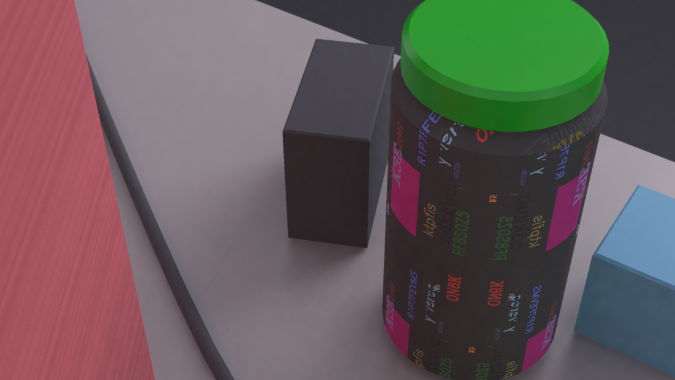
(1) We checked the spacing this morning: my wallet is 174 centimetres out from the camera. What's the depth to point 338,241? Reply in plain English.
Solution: Around 43 centimetres.
